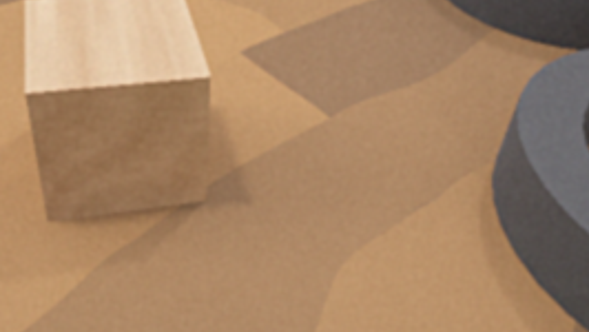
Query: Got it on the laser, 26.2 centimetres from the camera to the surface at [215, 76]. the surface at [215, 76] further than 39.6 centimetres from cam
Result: no
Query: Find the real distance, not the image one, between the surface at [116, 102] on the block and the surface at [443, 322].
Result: 10.5 centimetres
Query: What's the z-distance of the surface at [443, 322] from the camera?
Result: 19.1 centimetres
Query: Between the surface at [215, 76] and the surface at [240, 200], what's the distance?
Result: 6.6 centimetres
